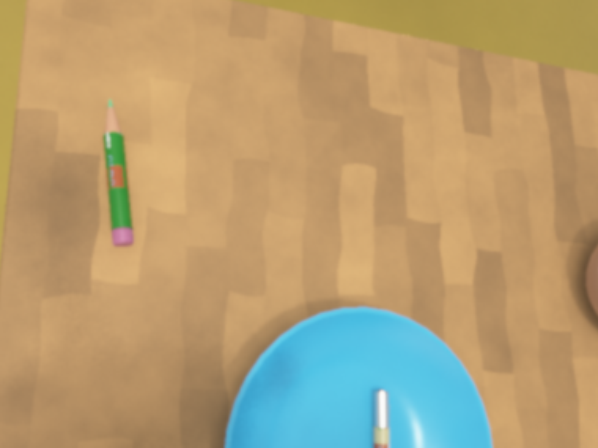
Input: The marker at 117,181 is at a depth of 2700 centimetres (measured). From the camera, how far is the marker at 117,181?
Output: That 2700 centimetres doesn't fit this picture. I'd estimate 28.5 centimetres.
